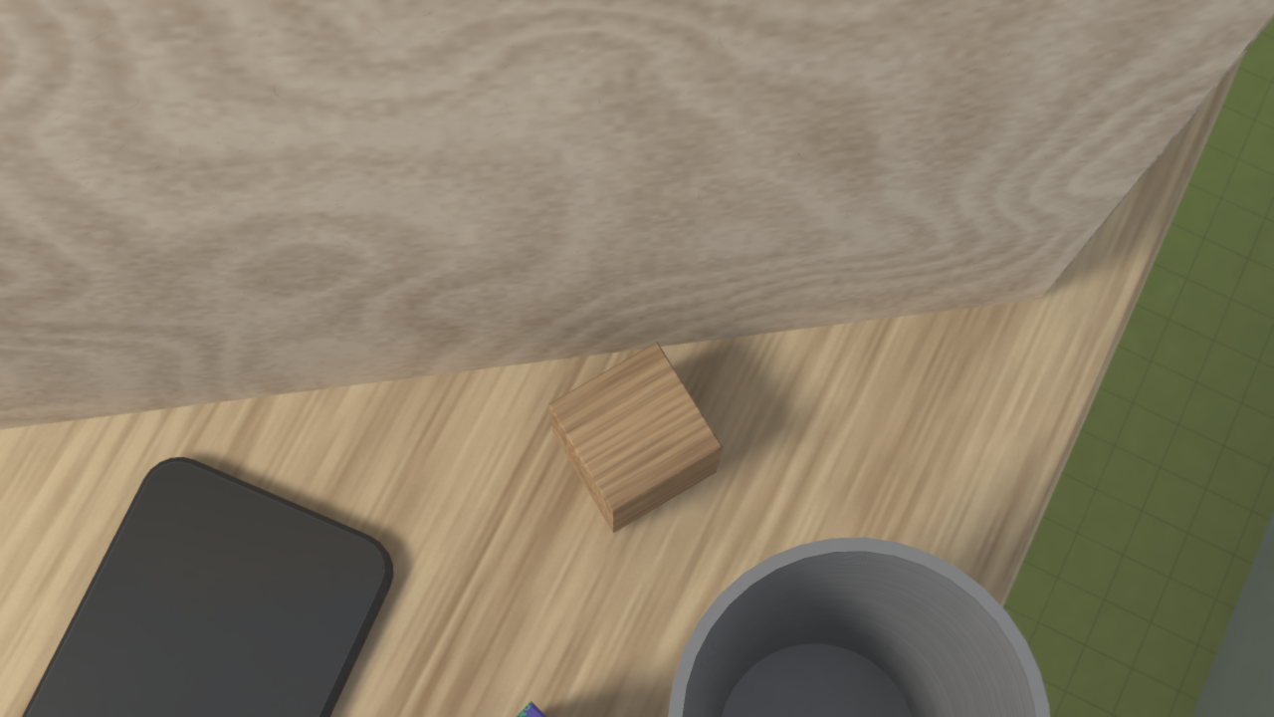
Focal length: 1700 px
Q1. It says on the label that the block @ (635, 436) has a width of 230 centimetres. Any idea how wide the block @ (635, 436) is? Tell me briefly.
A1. 230 centimetres can't be right. It looks like about 3.4 centimetres.

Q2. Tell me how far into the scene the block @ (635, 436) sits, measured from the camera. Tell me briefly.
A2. 42.8 centimetres or so.

